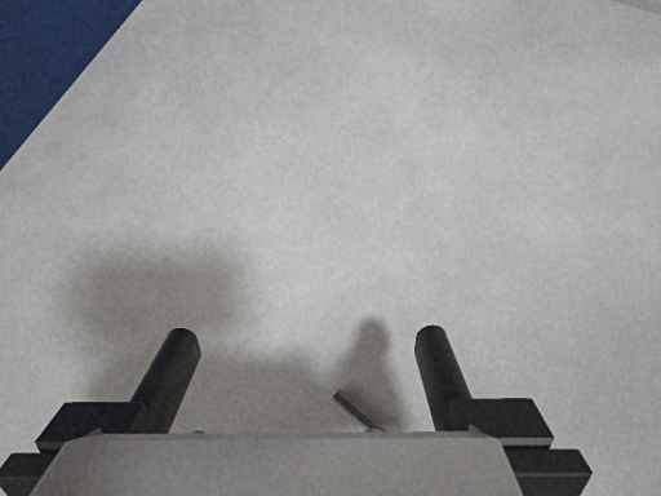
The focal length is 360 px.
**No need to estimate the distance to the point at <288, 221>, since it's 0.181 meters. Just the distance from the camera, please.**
0.181 meters, going by the figure you gave.

